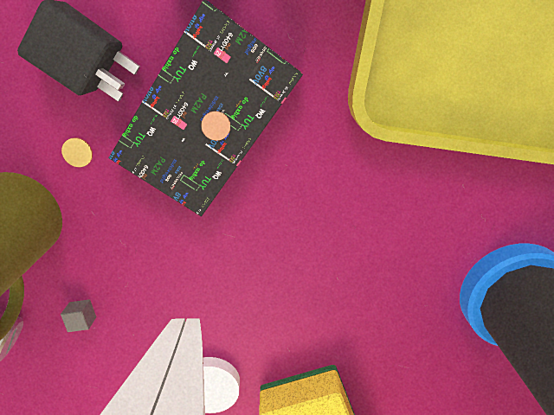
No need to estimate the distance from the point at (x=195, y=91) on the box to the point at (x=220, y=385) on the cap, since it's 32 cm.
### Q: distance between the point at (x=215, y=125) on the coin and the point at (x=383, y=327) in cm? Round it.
28

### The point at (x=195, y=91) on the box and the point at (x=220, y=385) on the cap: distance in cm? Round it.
32

